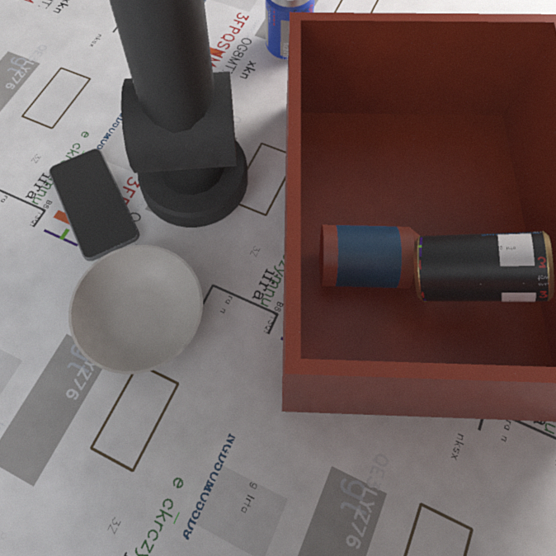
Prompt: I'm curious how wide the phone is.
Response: The phone: about 70 millimeters.

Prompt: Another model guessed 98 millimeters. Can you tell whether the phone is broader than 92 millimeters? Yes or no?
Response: no

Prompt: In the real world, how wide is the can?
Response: Probably around 63 millimeters.

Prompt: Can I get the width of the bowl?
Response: It's about 145 millimeters across.

